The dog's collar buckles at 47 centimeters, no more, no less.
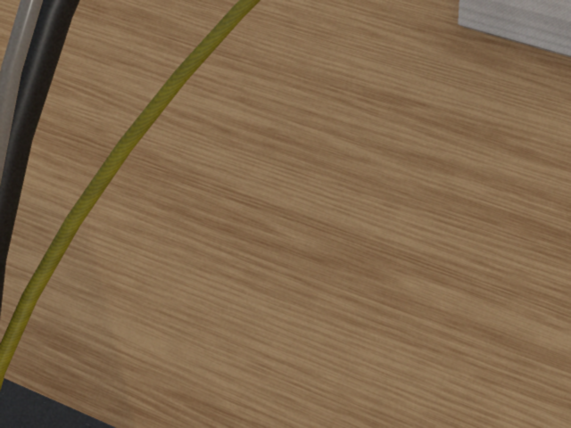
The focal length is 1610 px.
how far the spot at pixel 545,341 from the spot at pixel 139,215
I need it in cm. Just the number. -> 14.3
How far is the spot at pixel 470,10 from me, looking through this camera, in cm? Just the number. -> 62.3
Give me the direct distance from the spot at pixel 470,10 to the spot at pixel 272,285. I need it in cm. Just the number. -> 17.3
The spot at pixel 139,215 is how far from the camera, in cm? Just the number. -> 53.6
